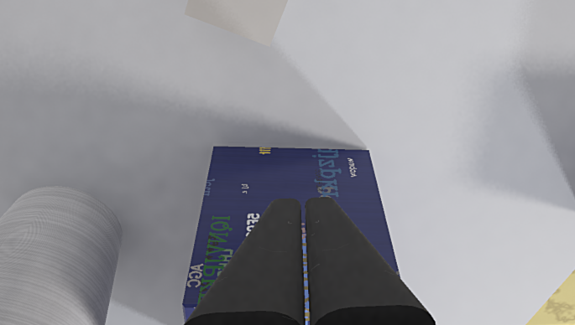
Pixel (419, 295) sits 30cm from the camera.
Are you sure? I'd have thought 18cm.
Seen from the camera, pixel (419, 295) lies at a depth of 30cm.
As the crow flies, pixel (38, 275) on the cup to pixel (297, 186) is 10cm.
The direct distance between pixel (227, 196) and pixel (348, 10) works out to 9cm.
